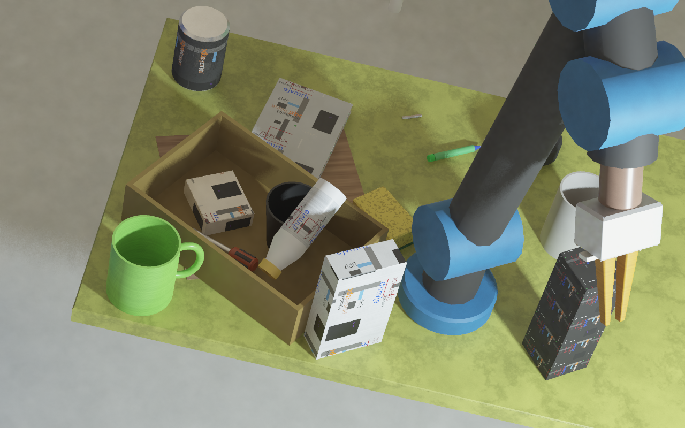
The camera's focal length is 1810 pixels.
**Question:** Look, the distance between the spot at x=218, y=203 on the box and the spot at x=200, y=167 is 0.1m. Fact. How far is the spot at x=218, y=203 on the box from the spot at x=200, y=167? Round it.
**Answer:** 0.1m

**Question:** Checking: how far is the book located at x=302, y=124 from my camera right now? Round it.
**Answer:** 2.8m

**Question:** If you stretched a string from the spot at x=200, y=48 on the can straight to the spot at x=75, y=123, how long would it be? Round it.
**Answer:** 1.1m

